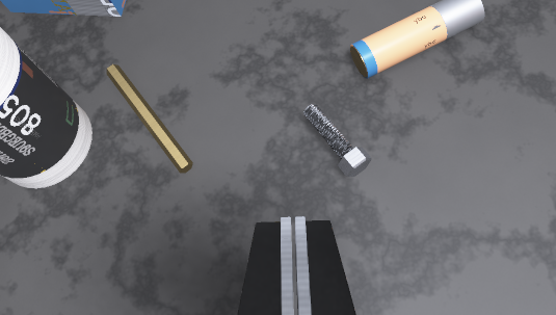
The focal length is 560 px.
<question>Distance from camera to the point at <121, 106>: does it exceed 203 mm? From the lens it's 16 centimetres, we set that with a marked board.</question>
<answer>no</answer>
